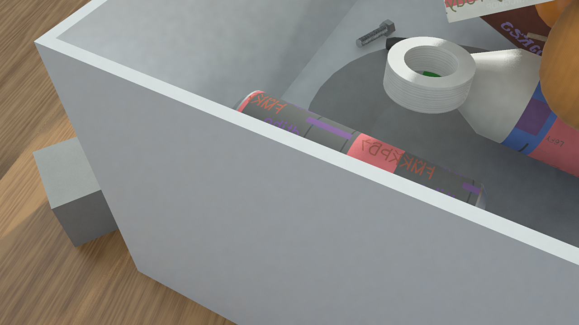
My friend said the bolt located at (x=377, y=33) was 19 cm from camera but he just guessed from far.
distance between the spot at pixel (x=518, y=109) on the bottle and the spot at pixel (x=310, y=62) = 18.2 cm.
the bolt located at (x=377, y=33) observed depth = 44.1 cm.
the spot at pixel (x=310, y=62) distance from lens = 42.6 cm.
